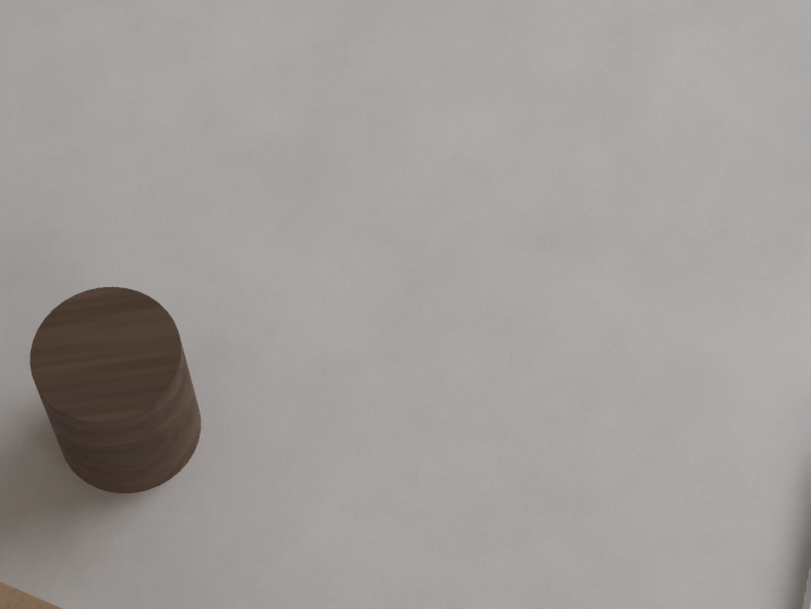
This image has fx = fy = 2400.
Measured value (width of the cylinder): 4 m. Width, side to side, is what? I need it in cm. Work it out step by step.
4 m can't be right, so I'll go by the picture.
Distance ≈ 61.9 cm
Endpoints: (48, 417), (186, 363)
Apparent size = √((186 - 48)² + (417 - 363)²) = 148 px
Actual size = distance · apparent size / focal length = 61.9 · 148 / 2400 = 3.8 cm
